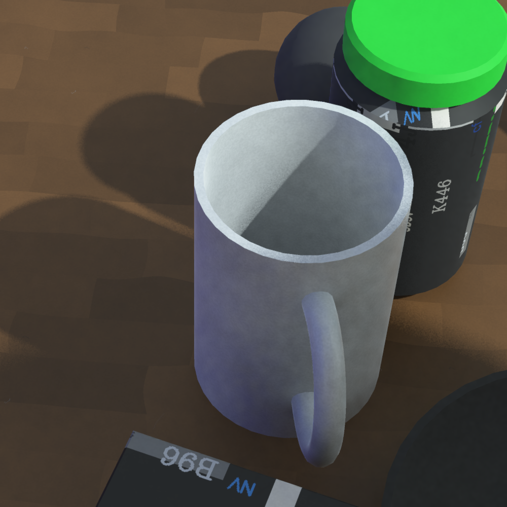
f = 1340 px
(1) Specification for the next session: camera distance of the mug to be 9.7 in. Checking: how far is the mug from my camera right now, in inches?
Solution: 16.5 in
